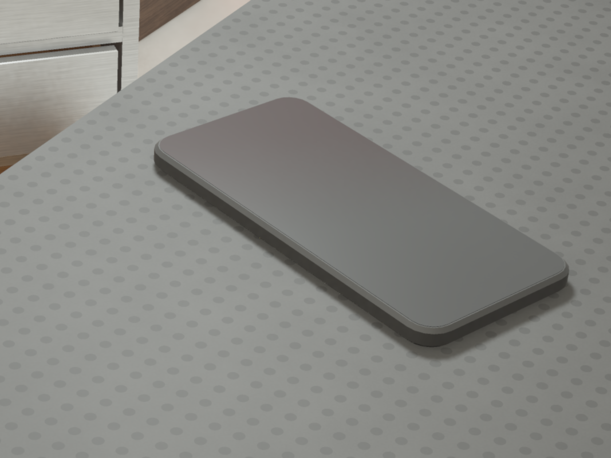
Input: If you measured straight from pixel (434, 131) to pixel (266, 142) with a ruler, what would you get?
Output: 3 inches
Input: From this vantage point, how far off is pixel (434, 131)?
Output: 31 inches
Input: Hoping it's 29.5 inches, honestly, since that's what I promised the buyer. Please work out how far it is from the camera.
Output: 31 inches
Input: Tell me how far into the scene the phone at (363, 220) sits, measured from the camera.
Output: 27.9 inches
